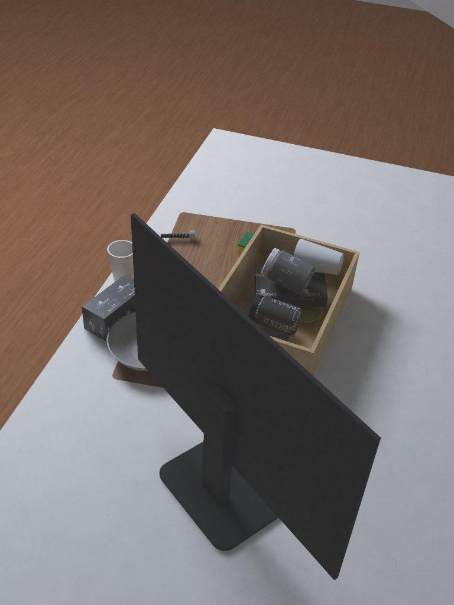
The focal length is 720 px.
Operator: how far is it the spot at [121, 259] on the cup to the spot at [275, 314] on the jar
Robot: roughly 0.416 metres
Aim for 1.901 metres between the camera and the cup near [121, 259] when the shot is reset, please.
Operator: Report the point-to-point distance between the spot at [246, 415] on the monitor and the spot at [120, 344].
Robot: roughly 0.555 metres
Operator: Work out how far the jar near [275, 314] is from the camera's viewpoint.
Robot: roughly 1.611 metres
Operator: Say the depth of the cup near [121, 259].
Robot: roughly 1.759 metres
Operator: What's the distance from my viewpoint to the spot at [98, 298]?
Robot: roughly 1.676 metres
